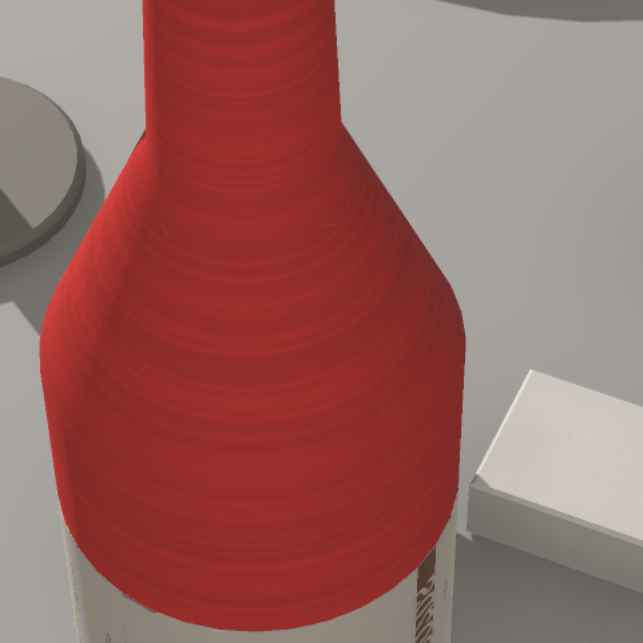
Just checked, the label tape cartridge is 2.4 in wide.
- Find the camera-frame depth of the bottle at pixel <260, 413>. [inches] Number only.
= 17.5
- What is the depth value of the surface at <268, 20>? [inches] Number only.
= 15.8
